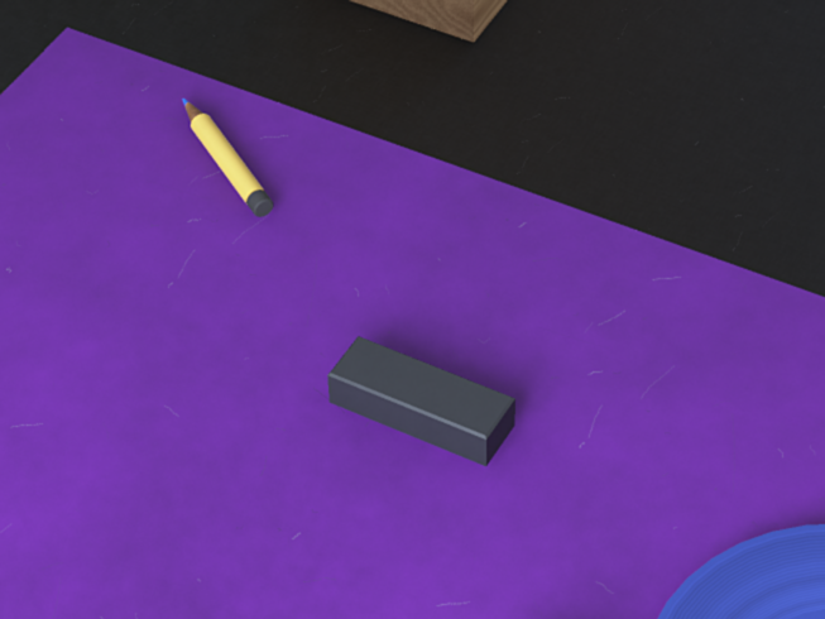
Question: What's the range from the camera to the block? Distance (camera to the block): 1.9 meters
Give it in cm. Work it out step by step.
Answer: Distance ≈ 190.0 cm (from the question)
There's nothing to calculate: the depth is 190.0 cm.
